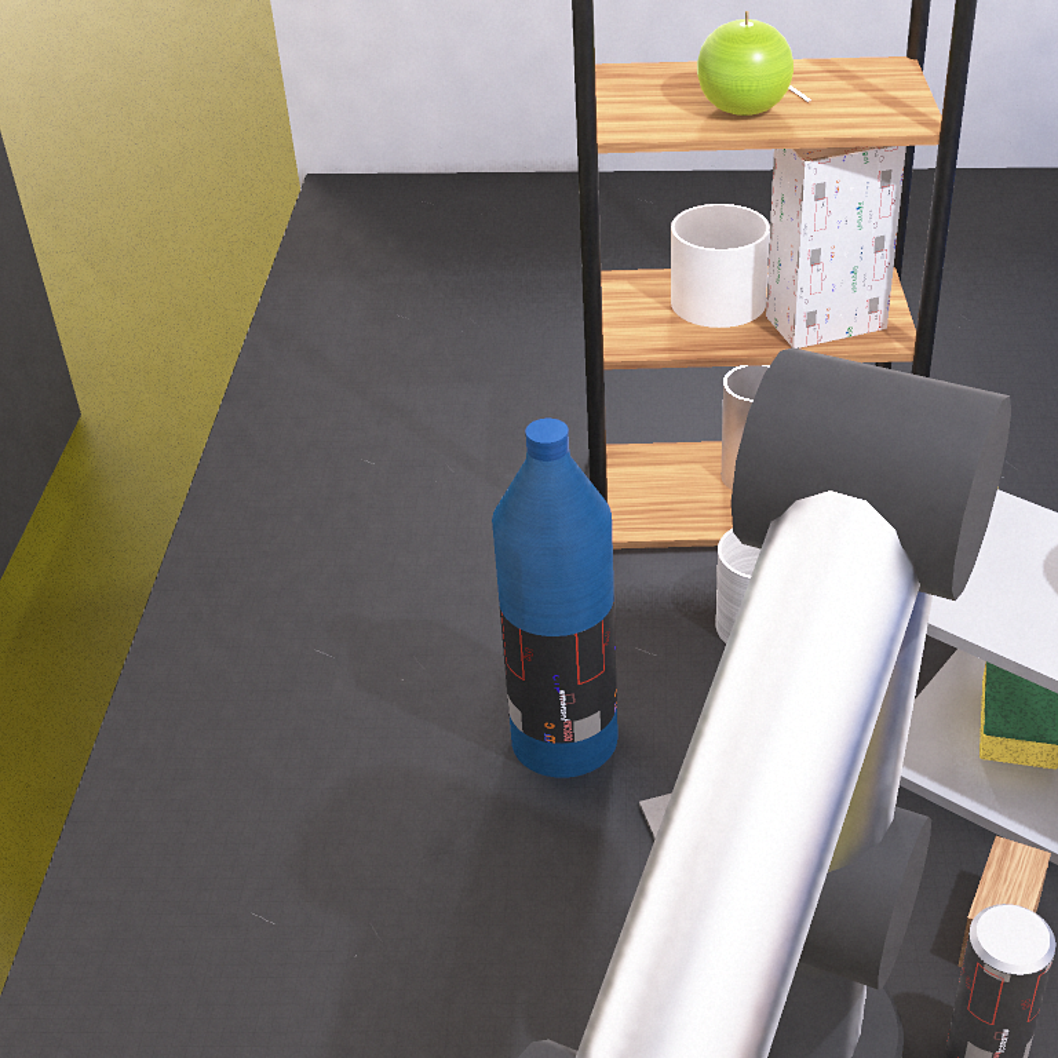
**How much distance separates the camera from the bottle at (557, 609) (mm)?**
About 1144 mm.

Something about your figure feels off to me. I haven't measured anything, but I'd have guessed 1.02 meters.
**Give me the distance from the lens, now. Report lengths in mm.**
About 1144 mm.

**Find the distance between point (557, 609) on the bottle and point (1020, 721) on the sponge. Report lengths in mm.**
About 385 mm.

